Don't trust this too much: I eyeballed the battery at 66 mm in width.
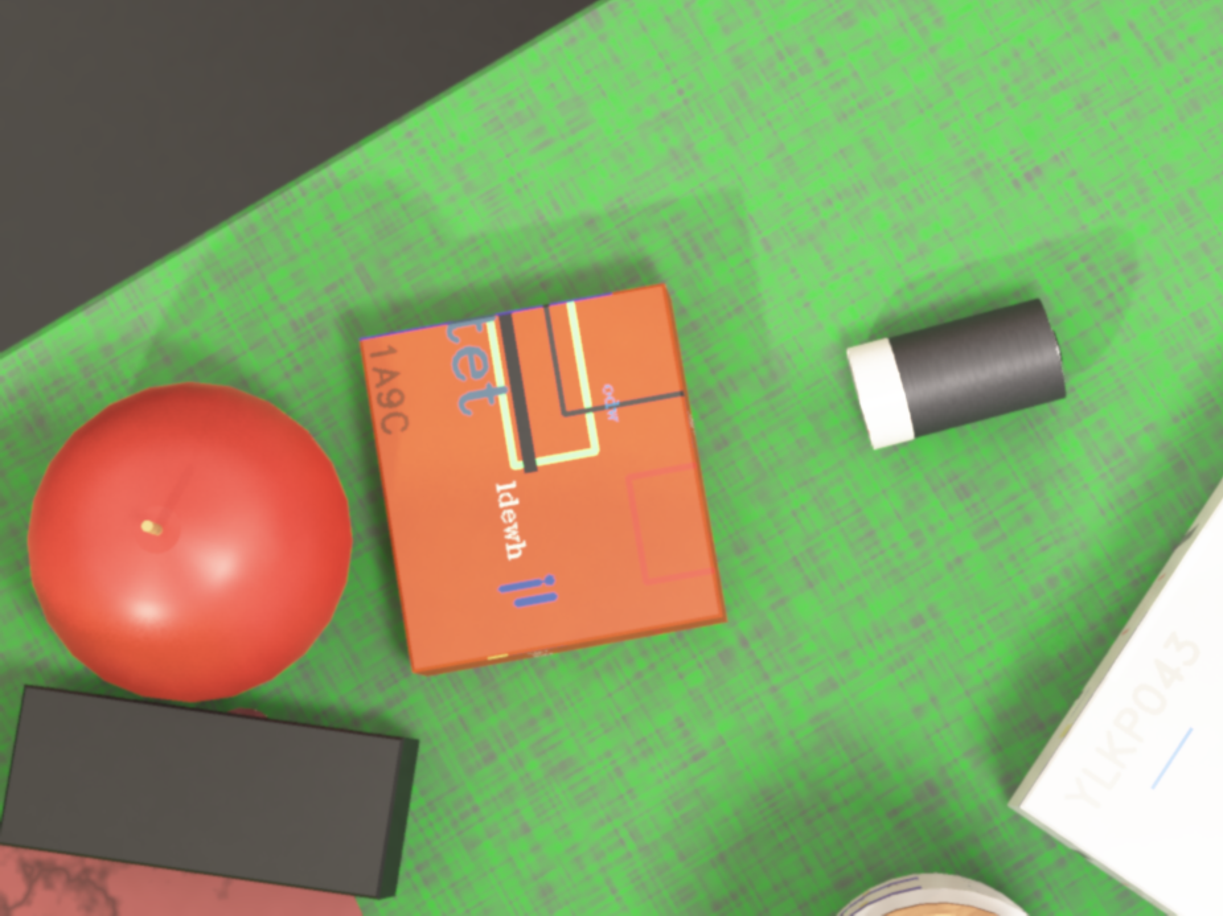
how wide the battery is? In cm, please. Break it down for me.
Distance from the camera ≈ 77.7 cm
Opposite edges: (945, 322), (971, 422)
Size in pixels = √((971 − 945)² + (422 − 322)²) = 103 px
Focal length ≈ 3150 px
Real size = distance from the camera × size in pixels / focal length = 77.7 × 103 / 3150 = 2.5 cm
